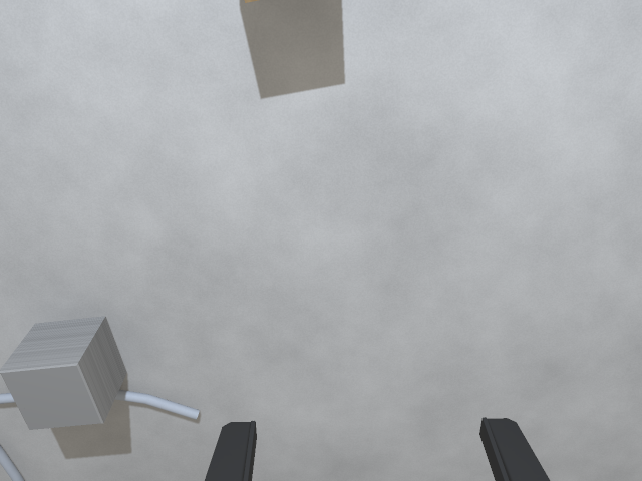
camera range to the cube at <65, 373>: 26 cm
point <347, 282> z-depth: 28 cm
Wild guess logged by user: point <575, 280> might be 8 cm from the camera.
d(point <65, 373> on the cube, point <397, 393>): 17 cm
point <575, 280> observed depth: 28 cm
